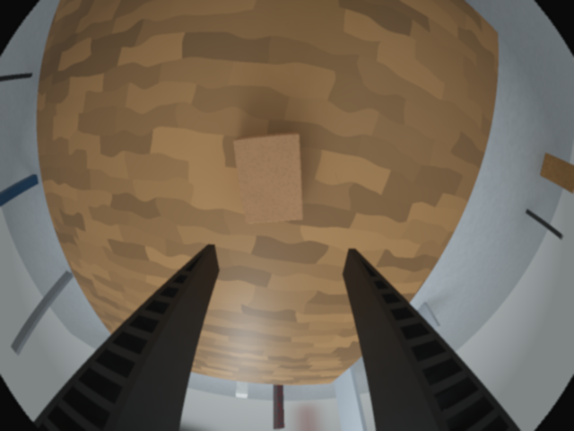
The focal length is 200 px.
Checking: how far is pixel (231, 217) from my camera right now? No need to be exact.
approximately 22 centimetres
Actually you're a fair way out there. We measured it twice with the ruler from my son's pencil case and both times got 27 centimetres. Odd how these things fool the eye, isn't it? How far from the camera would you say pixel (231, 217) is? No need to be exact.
27 centimetres
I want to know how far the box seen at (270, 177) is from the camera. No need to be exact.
approximately 22 centimetres
